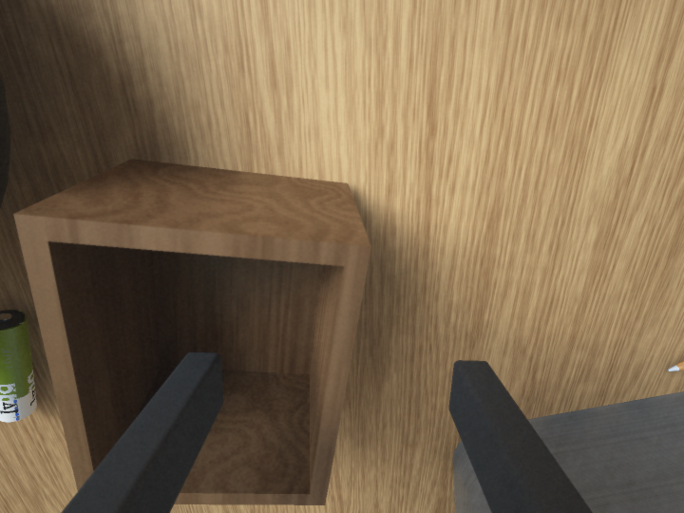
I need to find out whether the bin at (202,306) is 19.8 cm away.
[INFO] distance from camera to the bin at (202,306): 16.4 cm
